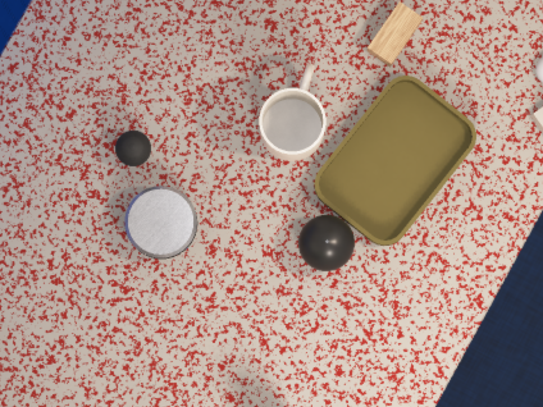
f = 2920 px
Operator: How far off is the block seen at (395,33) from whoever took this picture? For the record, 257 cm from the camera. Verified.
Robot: 257 cm
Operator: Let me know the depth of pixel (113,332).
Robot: 258 cm
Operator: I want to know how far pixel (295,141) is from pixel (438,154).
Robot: 13 cm
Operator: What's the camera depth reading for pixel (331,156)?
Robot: 257 cm
